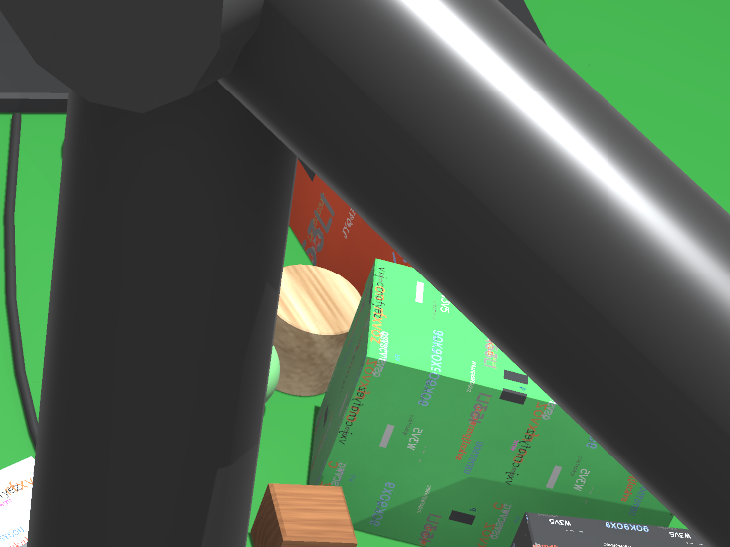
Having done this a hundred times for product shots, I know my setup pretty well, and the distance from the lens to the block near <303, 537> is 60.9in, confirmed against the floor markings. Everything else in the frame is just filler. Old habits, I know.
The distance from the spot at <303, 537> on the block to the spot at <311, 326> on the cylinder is 4.8in.
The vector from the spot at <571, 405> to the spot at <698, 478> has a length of 1.6in.
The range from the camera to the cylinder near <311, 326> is 64.4in.
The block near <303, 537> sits 60.9in from the camera.
